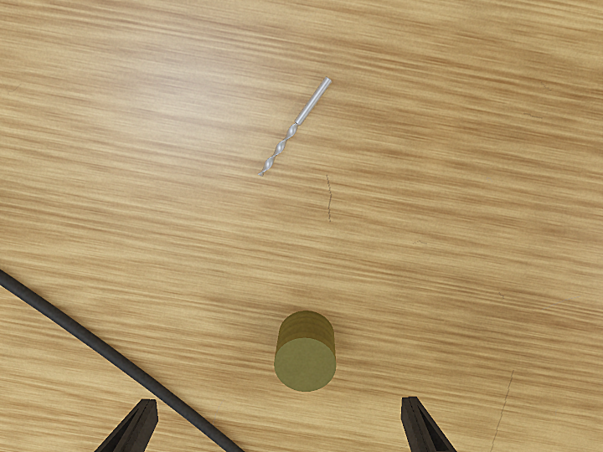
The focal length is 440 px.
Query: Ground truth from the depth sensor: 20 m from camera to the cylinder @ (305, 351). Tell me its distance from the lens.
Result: I think there's been a mix-up: it looks like 19.6 centimetres, not 20 m.
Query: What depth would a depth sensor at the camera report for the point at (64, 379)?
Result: 23.5 centimetres
